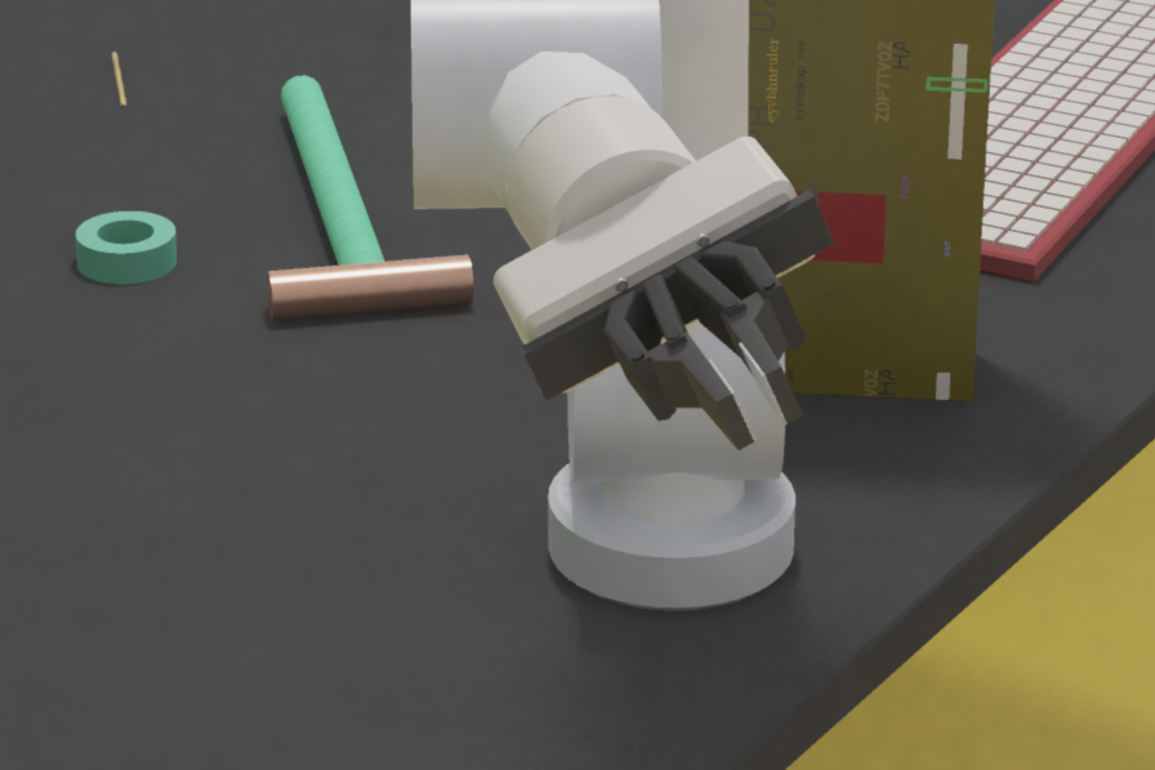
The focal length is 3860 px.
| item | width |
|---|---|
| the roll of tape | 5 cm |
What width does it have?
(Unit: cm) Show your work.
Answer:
Actual size ≈ 5.0 cm (given)
There's nothing to calculate: the width is 5.0 cm.
